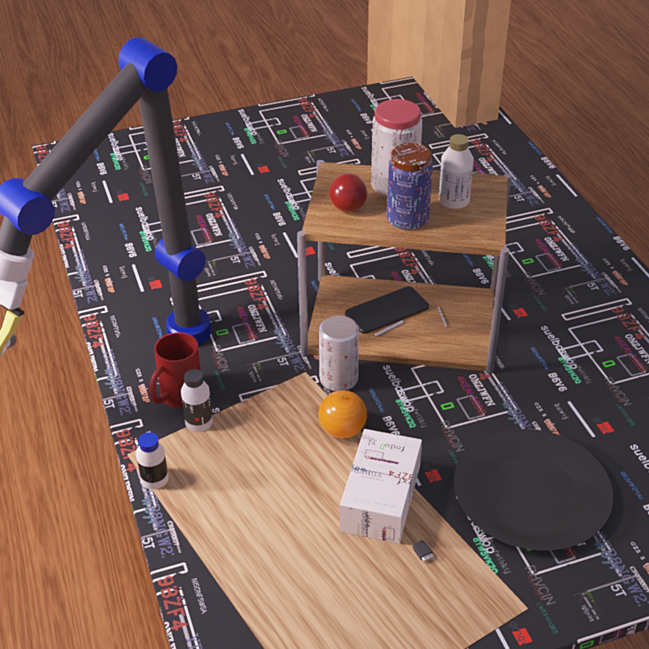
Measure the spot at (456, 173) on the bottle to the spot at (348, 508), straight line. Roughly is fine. 0.6m
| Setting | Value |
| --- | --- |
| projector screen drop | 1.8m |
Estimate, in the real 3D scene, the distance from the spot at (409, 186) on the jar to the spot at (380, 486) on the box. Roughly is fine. 0.5m
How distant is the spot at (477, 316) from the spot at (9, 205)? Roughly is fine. 0.9m
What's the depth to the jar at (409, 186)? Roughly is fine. 1.7m
